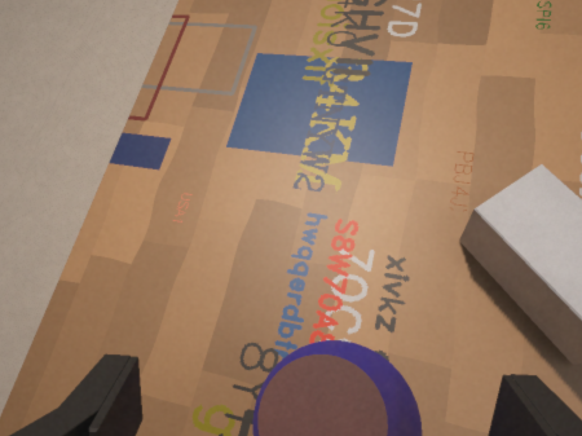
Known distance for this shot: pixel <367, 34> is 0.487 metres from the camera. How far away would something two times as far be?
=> 0.974 metres.
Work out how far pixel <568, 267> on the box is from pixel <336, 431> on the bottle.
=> Approx. 0.231 metres.
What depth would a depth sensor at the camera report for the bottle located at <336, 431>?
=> Approx. 0.137 metres.
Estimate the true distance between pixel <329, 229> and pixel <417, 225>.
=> Approx. 0.073 metres.
